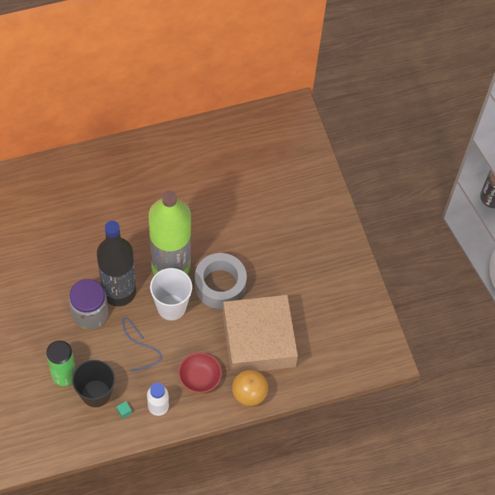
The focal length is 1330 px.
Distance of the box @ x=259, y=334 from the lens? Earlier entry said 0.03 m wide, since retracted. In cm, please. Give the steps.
Physical span ≈ 14.4 cm
Edges: (226, 338), (293, 330)
Span in pixels = √((293 − 226)² + (338 − 330)²) = 67 px
Depth = focal length × physical span ÷ span in pixels = 1330 × 14.4 ÷ 67 = 285.9 cm
